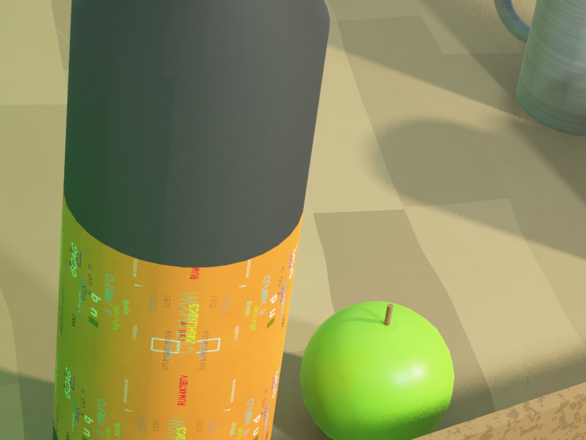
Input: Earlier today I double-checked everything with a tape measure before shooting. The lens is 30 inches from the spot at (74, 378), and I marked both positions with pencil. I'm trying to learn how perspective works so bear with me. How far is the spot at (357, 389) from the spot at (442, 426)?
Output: around 3 inches
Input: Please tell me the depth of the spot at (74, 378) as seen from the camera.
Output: 30 inches
